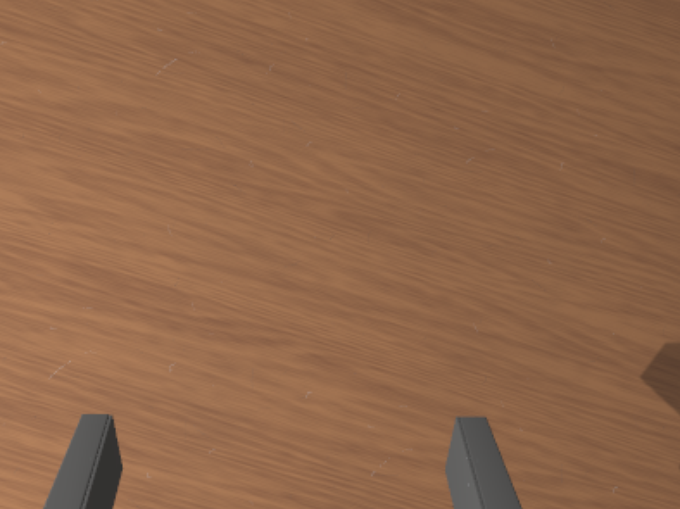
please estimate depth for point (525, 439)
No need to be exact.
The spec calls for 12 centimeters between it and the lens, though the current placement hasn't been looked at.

42 centimeters

